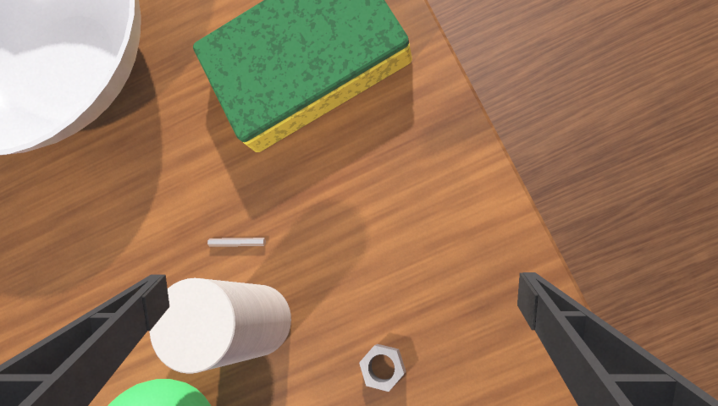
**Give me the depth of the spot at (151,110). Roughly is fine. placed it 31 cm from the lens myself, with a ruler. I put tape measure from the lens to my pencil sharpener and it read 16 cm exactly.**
31 cm

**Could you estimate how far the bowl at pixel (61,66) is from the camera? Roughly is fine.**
Approximately 32 cm

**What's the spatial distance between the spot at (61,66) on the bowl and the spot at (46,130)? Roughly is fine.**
Approximately 5 cm

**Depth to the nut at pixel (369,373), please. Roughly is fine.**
Approximately 25 cm

